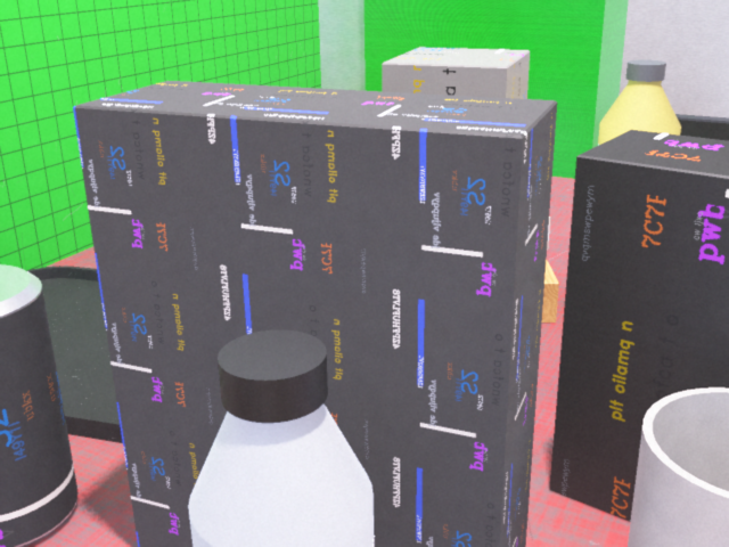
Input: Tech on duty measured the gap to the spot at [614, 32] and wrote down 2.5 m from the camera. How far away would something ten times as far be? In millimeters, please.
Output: 25000 millimeters
